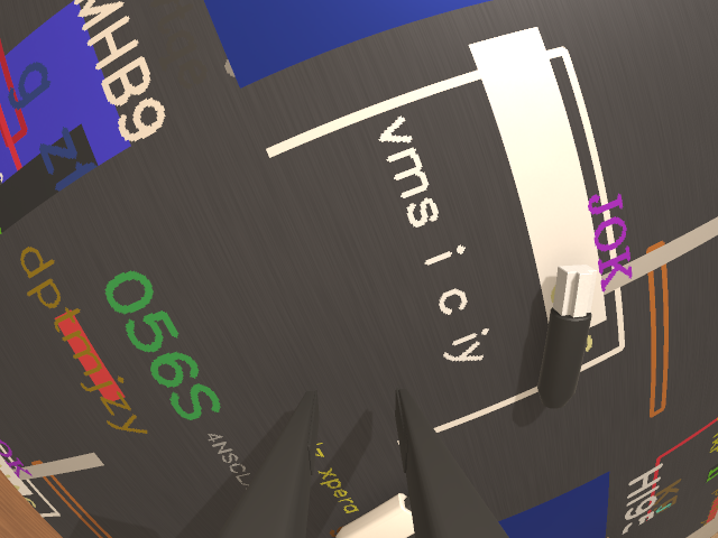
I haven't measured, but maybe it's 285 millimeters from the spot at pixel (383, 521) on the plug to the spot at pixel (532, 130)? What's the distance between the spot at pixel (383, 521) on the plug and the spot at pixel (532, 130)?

156 millimeters

